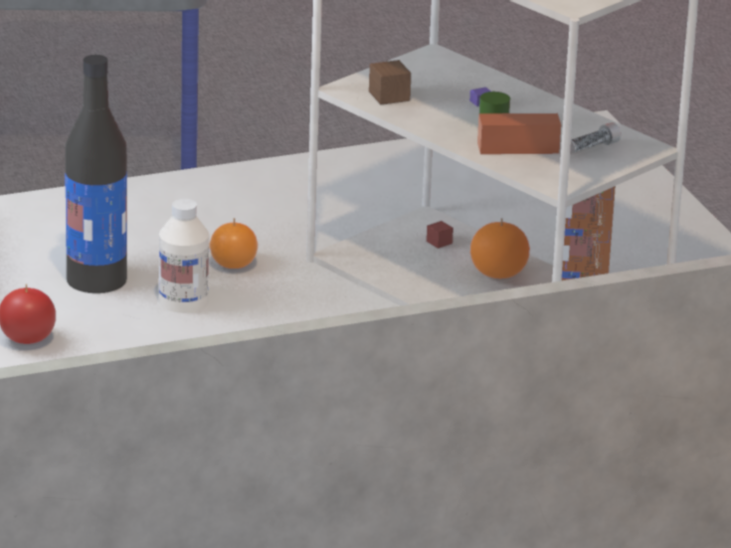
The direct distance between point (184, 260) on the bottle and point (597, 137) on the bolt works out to 0.52 meters.
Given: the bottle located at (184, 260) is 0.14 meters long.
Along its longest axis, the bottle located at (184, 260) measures 0.14 meters.
